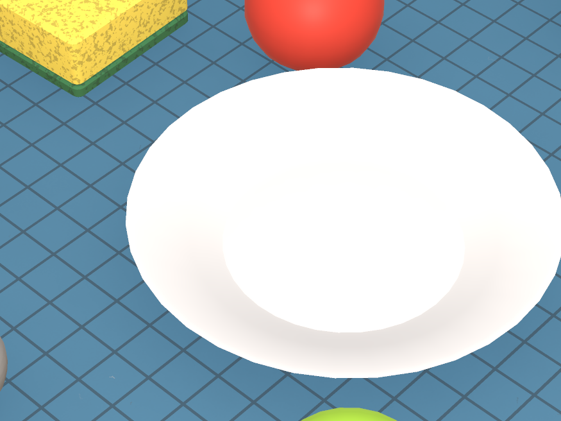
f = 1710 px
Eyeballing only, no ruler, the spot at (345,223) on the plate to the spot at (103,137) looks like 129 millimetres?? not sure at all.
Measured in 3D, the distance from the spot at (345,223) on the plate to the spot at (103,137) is 112 millimetres.
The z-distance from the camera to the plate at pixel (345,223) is 669 millimetres.
